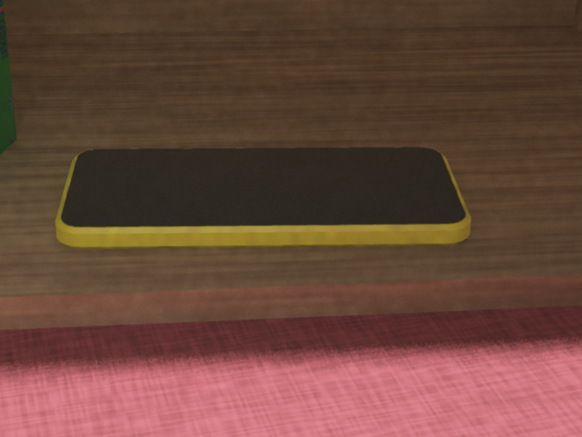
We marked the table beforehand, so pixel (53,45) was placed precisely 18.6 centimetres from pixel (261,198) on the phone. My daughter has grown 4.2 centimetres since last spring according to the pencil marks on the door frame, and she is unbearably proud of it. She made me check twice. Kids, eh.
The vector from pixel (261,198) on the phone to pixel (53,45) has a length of 18.6 centimetres.
